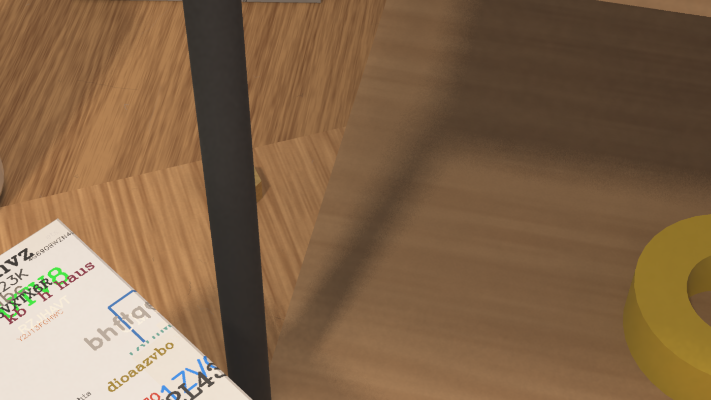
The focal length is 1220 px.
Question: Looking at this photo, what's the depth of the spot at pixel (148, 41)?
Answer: About 463 mm from the camera.

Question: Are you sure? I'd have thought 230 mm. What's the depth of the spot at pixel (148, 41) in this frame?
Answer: The camera is 463 mm from the spot at pixel (148, 41).

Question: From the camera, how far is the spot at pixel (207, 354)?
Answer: Approximately 367 mm.

